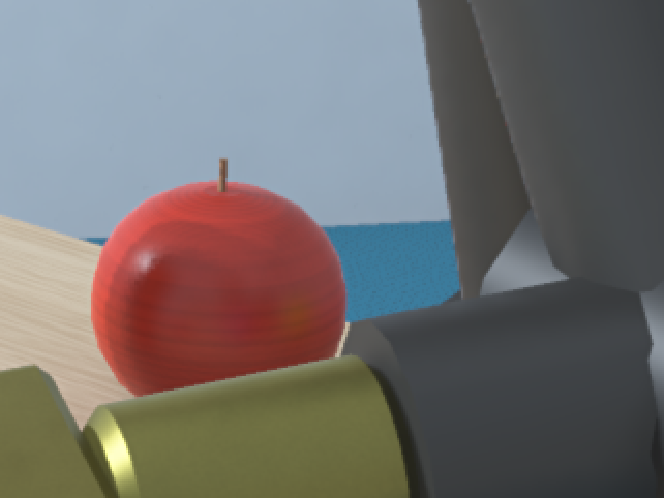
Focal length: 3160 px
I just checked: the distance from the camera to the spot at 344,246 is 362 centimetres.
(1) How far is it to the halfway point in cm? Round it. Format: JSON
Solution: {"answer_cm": 181}
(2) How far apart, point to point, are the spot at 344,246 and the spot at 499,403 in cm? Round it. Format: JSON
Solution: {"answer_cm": 307}
